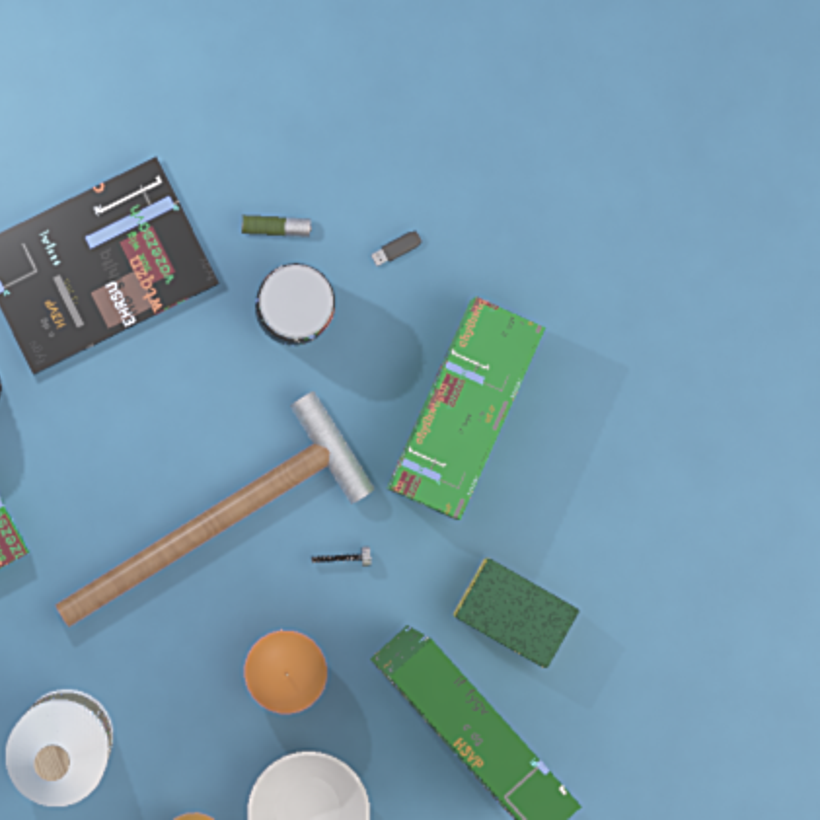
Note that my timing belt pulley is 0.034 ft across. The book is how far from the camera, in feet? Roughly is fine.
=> Estimated at 10 ft.
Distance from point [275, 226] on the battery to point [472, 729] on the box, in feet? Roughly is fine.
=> About 2 ft apart.
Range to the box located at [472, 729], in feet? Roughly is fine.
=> Approximately 9 ft.
